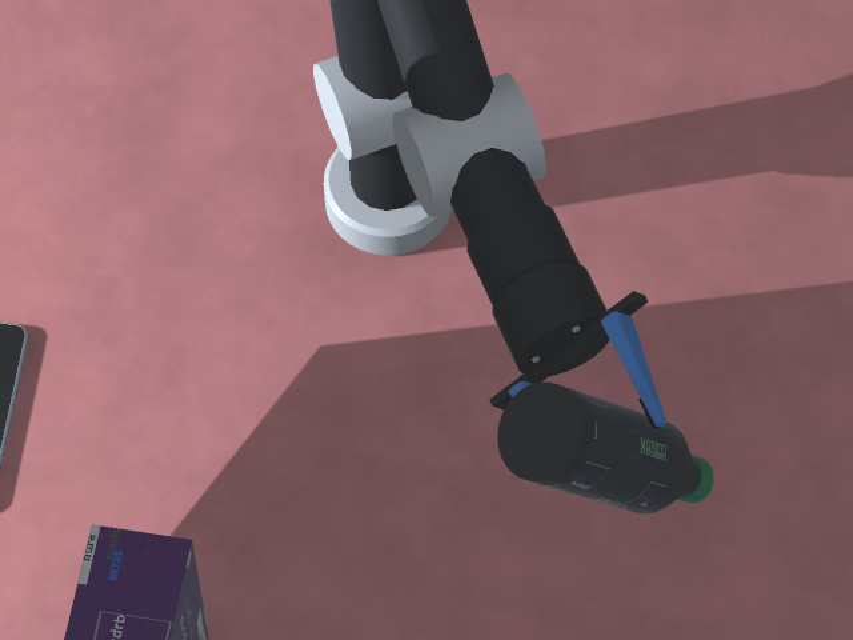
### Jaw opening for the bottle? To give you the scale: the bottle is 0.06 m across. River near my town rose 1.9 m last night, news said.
0.06 m

